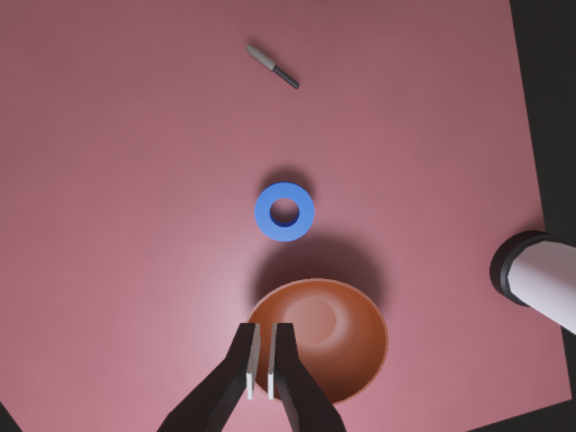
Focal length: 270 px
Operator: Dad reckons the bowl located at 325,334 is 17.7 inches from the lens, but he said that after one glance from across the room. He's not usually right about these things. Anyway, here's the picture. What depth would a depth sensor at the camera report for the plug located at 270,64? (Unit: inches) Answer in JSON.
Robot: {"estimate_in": 10.4}
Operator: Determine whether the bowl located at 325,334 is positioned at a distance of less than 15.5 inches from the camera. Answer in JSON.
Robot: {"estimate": true}
